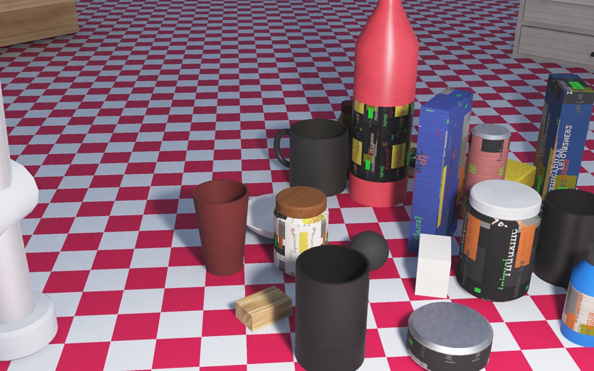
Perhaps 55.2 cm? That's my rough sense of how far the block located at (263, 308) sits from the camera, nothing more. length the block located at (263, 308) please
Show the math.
Distance from the camera ≈ 74.0 cm
Endpoints: (238, 319), (288, 297)
Span in pixels = sqrt((288 - 238)^2 + (319 - 297)^2) = 55 px
Focal length ≈ 670 px
Physical span = distance from the camera * span in pixels / focal length = 74.0 * 55 / 670 = 6.1 cm
